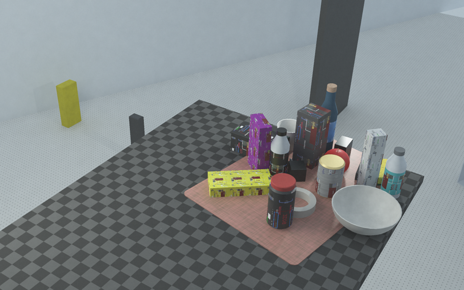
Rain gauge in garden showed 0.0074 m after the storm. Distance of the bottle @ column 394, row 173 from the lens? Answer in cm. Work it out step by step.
Physical span ≈ 5.6 cm
Edge pixels: (384, 169), (404, 174)
Span in pixels = sqrt((404 - 384)^2 + (174 - 169)^2) = 21 px
Focal length ≈ 550 px
Distance = focal length * physical span / span in pixels = 550 * 5.6 / 21 = 146.7 cm
